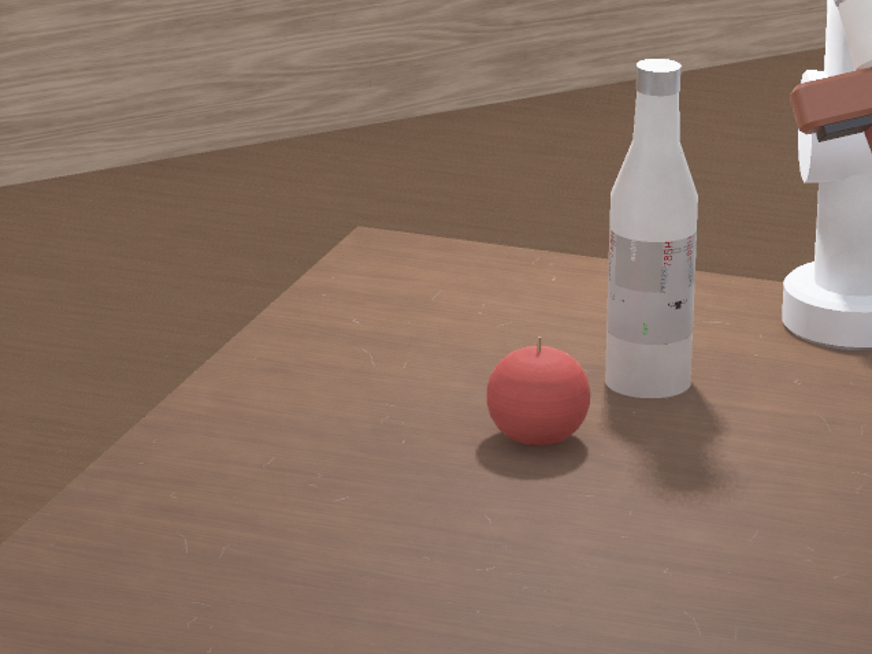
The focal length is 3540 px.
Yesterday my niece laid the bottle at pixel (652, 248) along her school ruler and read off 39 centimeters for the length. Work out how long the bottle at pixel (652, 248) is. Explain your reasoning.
Actual size ~ 39.0 cm (your figure)
There's nothing to calculate: the length is 39.0 cm.
